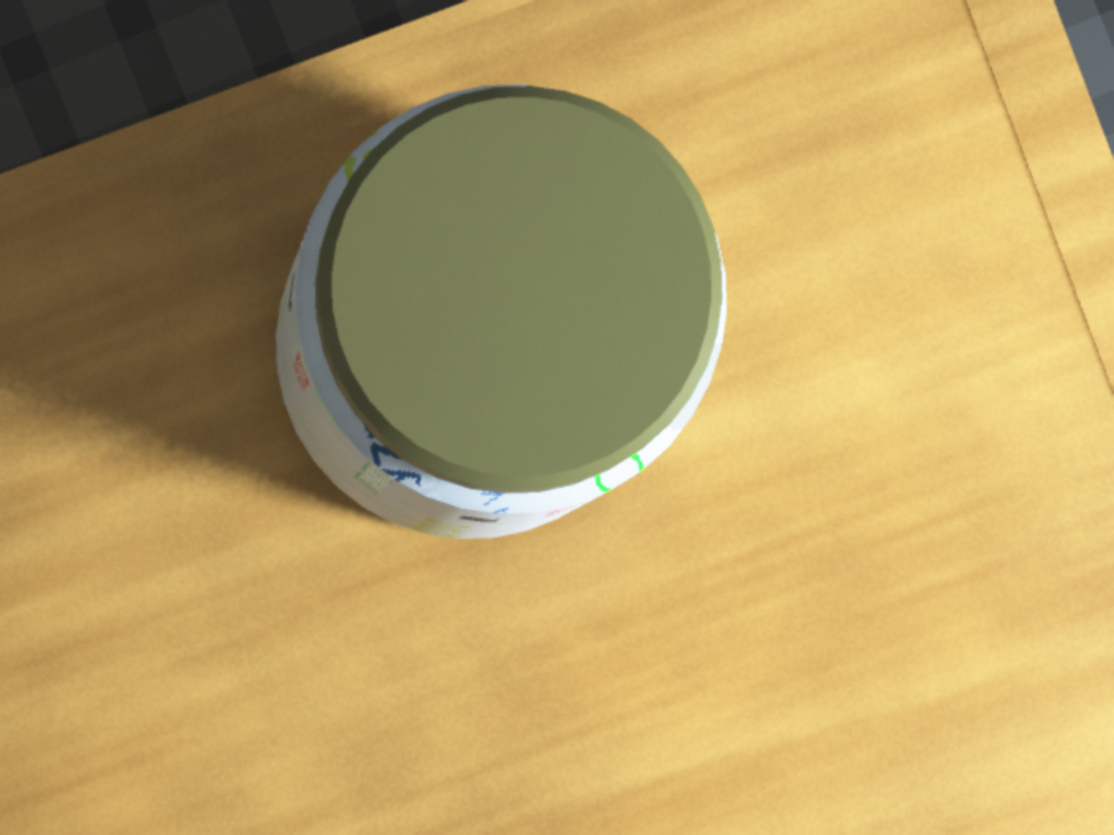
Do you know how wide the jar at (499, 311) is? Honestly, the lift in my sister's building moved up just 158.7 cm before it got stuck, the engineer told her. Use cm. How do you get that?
Depth ≈ 77.1 cm
Edges: (300, 247), (708, 383)
Size in pixels = √((708 - 300)² + (383 - 247)²) = 430 px
Focal length ≈ 4970 px
Actual size = depth · size in pixels / focal length = 77.1 · 430 / 4970 = 6.7 cm
